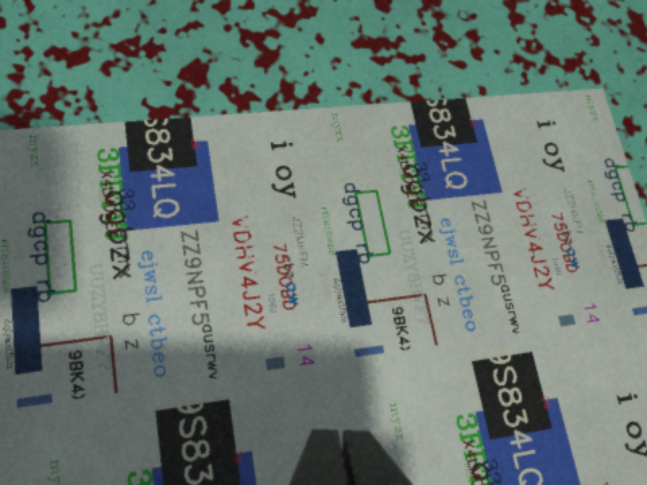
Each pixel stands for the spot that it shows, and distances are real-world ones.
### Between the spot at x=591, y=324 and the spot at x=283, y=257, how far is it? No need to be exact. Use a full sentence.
The direct distance between the spot at x=283, y=257 and the spot at x=591, y=324 works out to 12 cm.

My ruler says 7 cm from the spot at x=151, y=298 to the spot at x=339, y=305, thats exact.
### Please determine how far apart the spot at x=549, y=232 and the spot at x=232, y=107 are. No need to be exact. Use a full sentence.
Taking depth into account, the spot at x=549, y=232 and the spot at x=232, y=107 are 14 cm apart.

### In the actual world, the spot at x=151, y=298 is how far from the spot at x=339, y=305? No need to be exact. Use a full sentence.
The Euclidean distance from the spot at x=151, y=298 to the spot at x=339, y=305 measures 7 cm.

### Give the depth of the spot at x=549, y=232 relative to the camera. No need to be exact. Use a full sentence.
The spot at x=549, y=232 sits 29 cm from the camera.

